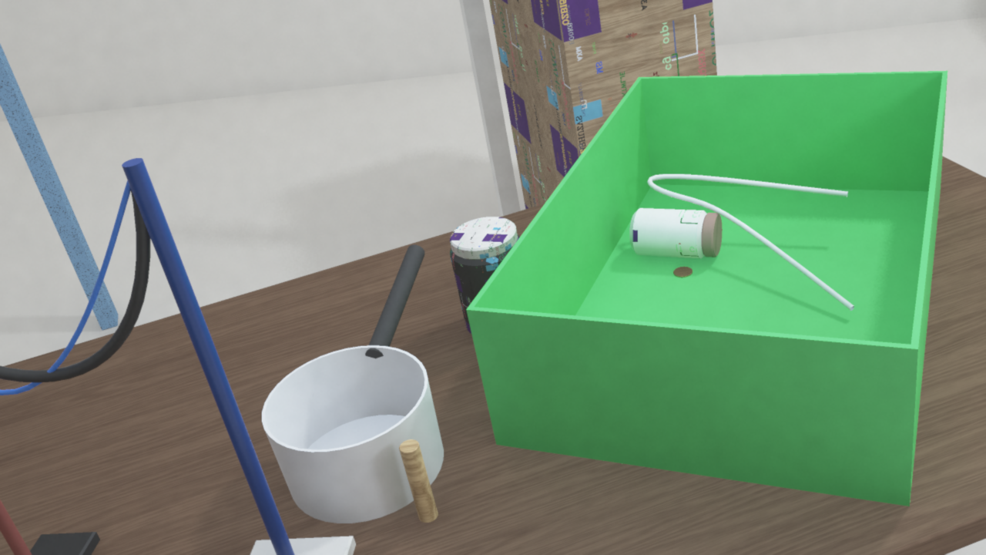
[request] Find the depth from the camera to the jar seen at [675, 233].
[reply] Approx. 124.9 cm.
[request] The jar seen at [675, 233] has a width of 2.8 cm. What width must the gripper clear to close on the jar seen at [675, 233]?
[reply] 2.8 cm.
